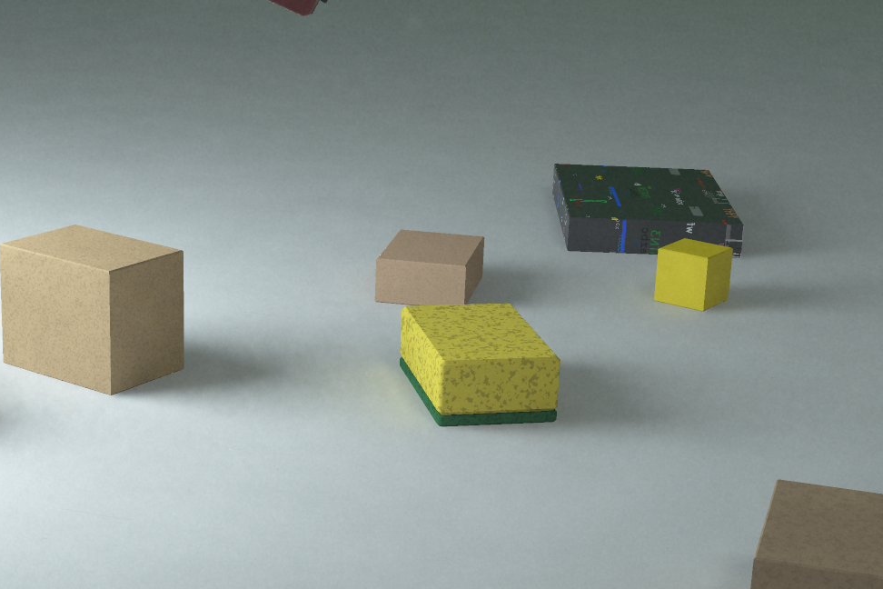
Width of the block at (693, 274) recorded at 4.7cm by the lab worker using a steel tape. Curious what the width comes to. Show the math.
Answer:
True span = 4.7 cm (as stated)
So the width is 4.7 cm.
